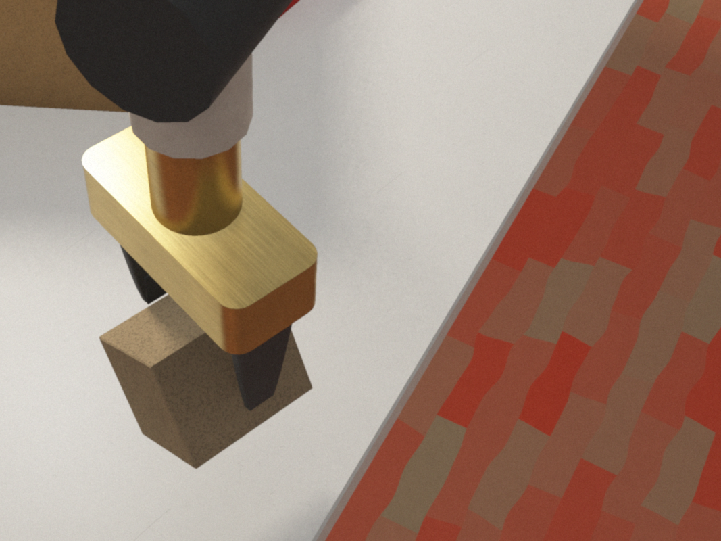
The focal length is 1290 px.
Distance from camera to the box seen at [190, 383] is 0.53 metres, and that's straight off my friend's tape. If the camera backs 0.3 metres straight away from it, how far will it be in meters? 0.83 metres
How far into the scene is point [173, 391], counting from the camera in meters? 0.526 metres
